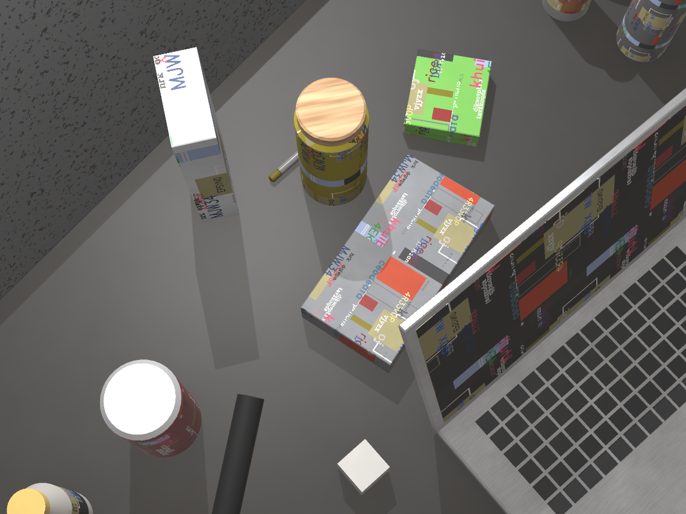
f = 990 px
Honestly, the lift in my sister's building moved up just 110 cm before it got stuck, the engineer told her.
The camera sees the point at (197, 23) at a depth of 143.1 cm.
